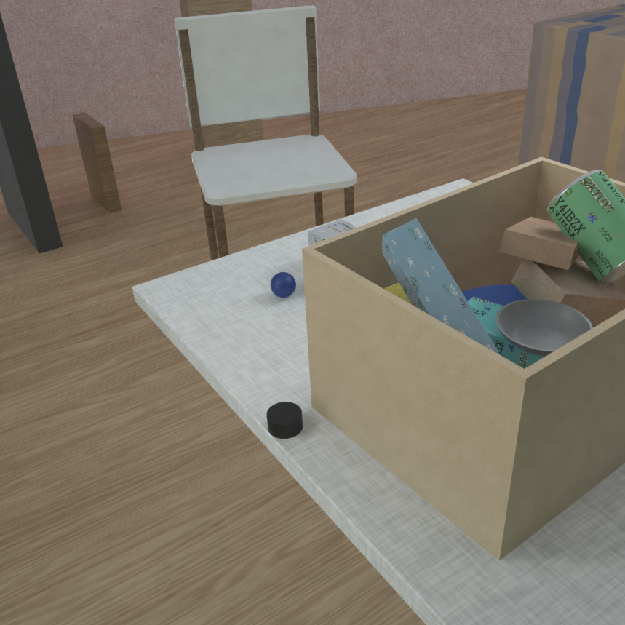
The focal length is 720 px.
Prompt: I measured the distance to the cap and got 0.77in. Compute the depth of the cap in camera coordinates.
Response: Roughly 33in. The 0.77in figure must have the wrong number or unit.

